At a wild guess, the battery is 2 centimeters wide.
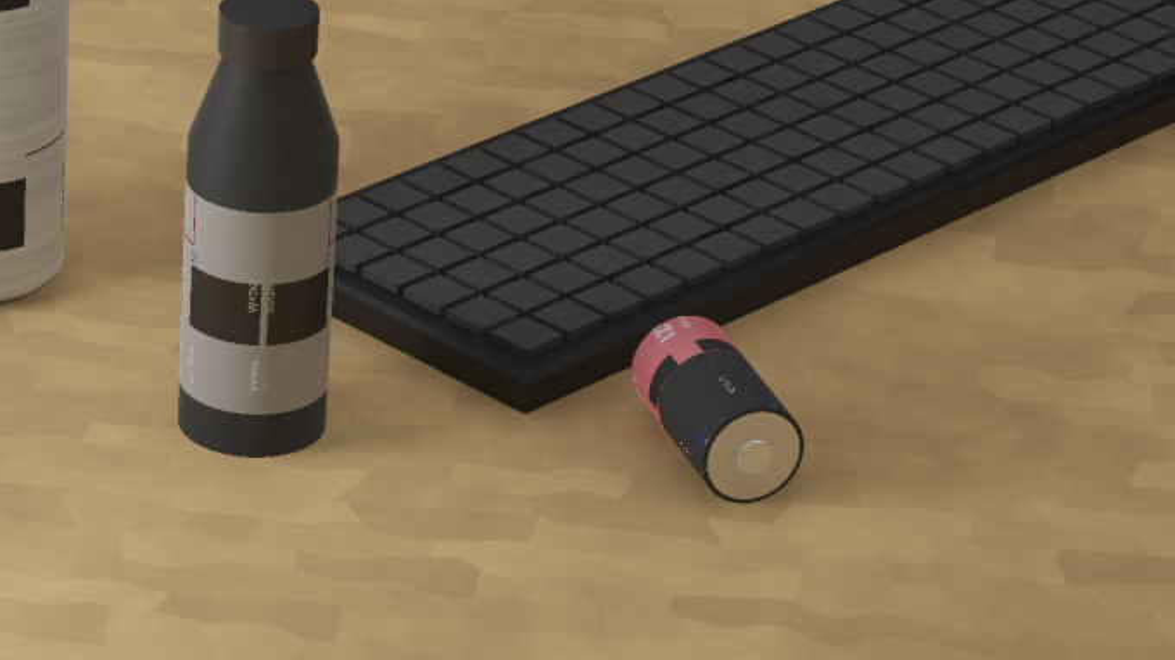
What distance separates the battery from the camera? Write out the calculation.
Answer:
True size: about 3.2 cm
Opposite edges: (674, 442), (759, 377)
Size in pixels = sqrt((759 - 674)^2 + (442 - 377)^2) = 107 px
Focal length: about 5090 px
Distance = focal length * true size / size in pixels = 5090 * 3.2 / 107 = 152.2 cm
